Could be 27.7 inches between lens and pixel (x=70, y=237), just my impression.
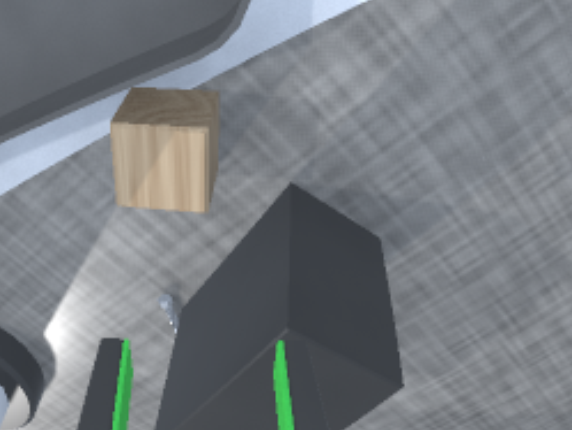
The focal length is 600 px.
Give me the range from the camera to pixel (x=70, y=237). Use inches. The camera sees pixel (x=70, y=237) at a depth of 10.3 inches.
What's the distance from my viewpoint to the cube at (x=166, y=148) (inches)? The camera sees the cube at (x=166, y=148) at a depth of 7.7 inches.
